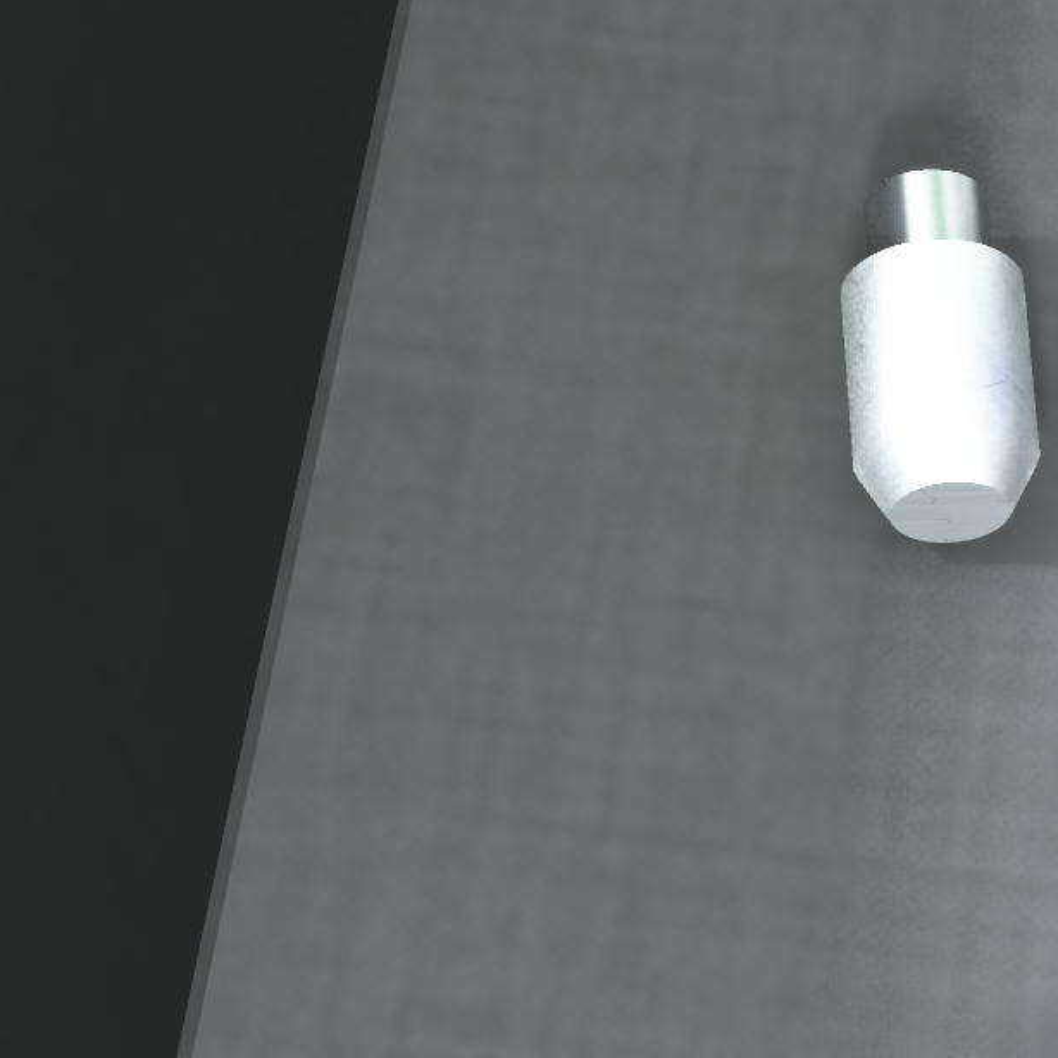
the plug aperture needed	2.1 centimetres.
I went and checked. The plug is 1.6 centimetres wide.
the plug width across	1.6 centimetres.
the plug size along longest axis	3.4 centimetres.
